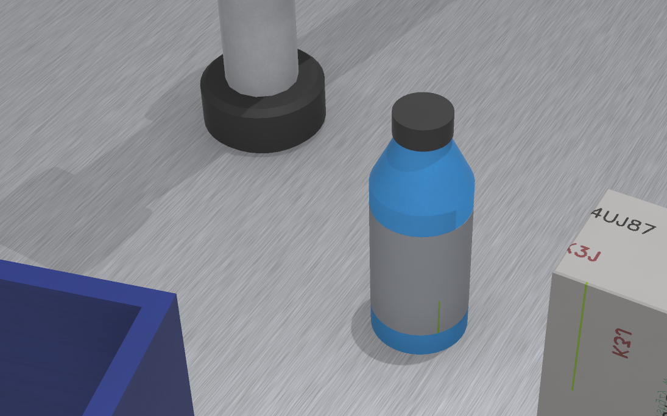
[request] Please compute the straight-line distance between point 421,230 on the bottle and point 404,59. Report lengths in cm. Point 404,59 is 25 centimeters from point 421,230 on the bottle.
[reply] 25
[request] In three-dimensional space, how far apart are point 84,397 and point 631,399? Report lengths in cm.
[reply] 21
